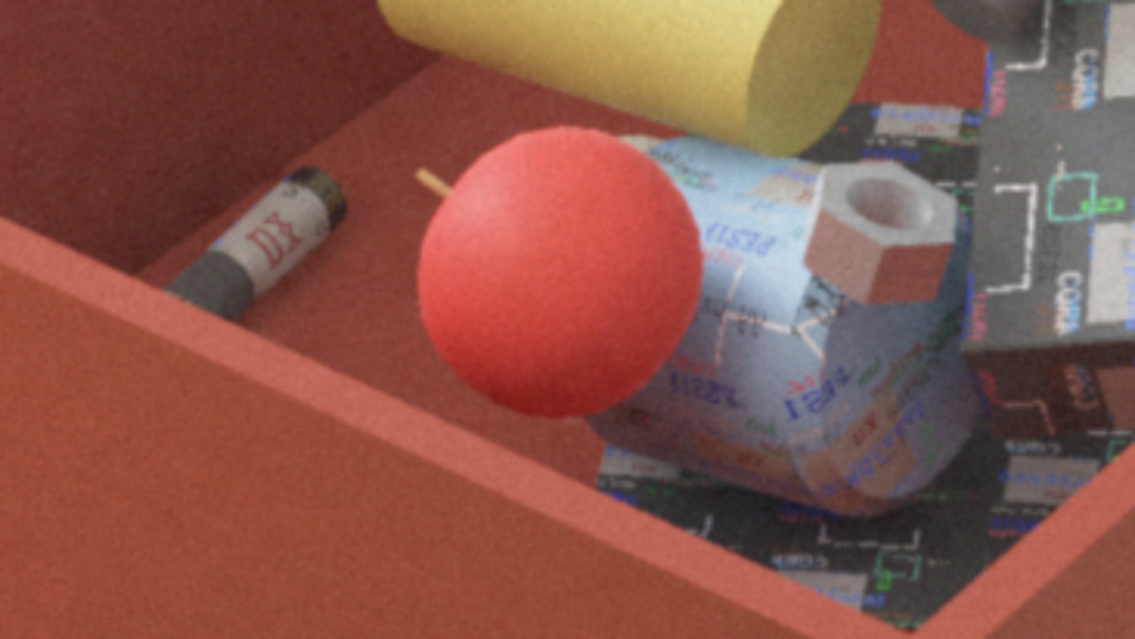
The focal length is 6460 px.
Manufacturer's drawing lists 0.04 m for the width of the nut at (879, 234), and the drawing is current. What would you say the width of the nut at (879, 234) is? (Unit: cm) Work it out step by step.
Physical size = 4.0 cm, as given
So the width is 4.0 cm.
